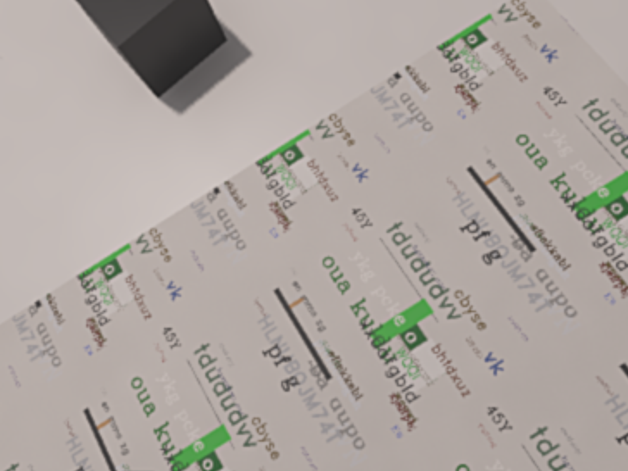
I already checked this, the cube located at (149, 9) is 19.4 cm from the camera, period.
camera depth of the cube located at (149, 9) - 19.4 cm
